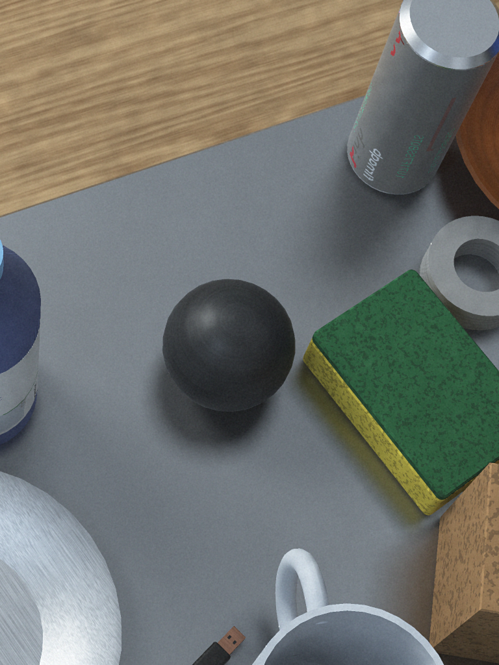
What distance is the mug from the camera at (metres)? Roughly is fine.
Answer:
0.65 m
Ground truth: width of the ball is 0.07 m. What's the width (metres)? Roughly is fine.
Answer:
0.07 m
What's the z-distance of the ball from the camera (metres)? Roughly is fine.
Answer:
0.77 m
